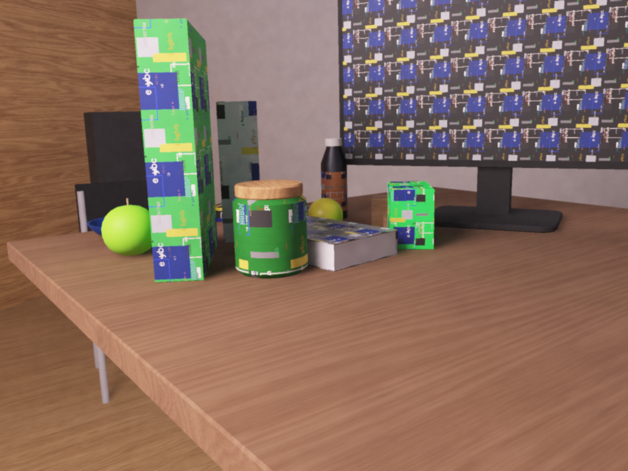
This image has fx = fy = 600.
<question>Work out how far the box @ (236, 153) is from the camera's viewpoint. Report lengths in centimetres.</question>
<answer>87.8 centimeters</answer>
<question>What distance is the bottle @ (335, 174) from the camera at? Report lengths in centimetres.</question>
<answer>105.9 centimeters</answer>
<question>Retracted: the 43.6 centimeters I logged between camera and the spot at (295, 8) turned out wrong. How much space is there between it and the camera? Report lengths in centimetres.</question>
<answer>418.7 centimeters</answer>
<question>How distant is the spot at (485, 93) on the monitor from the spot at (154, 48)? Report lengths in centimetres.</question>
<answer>57.4 centimeters</answer>
